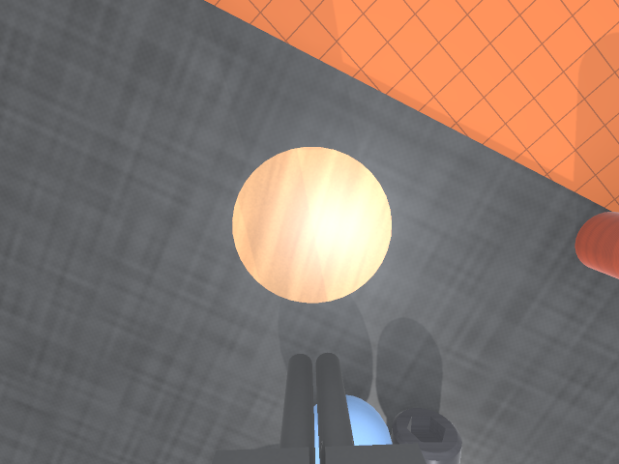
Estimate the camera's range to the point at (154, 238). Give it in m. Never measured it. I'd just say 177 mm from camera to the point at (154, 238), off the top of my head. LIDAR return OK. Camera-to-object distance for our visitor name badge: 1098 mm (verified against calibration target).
Along the camera's viewing axis, the point at (154, 238) is 0.158 metres out.
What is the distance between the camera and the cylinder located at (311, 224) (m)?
The distance from the camera to the cylinder located at (311, 224) is 0.101 metres.
